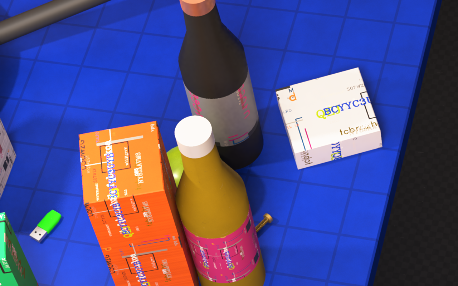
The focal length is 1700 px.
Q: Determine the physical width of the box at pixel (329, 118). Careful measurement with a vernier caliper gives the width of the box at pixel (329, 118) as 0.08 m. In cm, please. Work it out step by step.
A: Real span ≈ 8.0 cm (given)
So the width is 8.0 cm.
